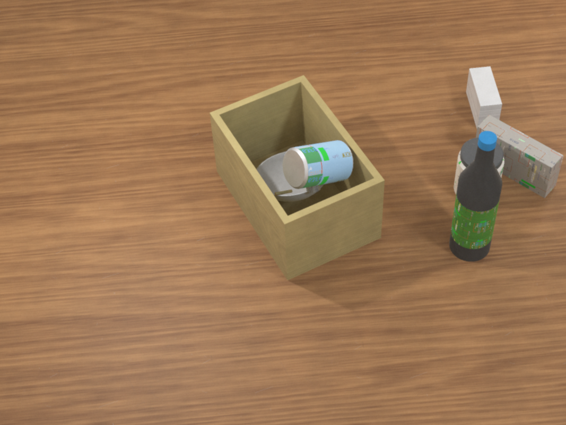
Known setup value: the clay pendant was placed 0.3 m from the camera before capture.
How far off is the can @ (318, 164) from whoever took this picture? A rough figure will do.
1.9 m

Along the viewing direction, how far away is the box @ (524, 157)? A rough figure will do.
2.1 m

